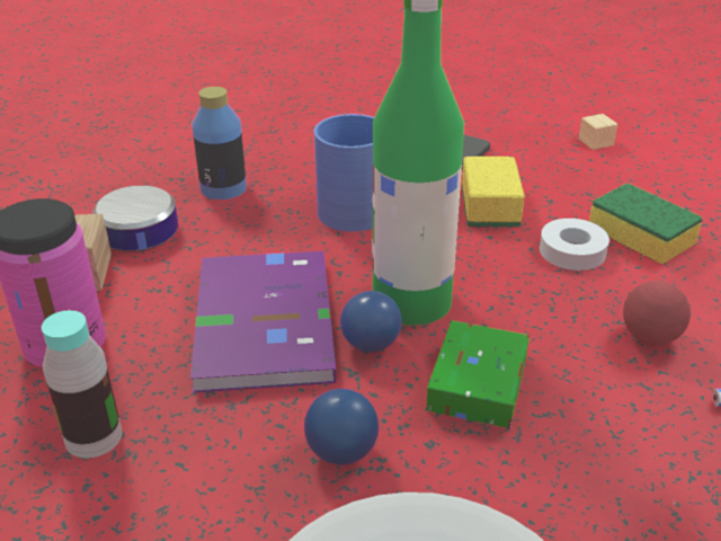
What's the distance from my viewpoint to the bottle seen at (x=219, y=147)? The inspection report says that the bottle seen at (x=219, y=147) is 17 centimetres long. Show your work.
Physical size = 17.0 cm (given)
Edges: (212, 86), (224, 198)
Size in pixels = sqrt((224 - 212)^2 + (198 - 86)^2) = 113 px
Focal length ≈ 860 px
Depth = focal length * physical size / size in pixels = 860 * 17.0 / 113 = 129.4 cm
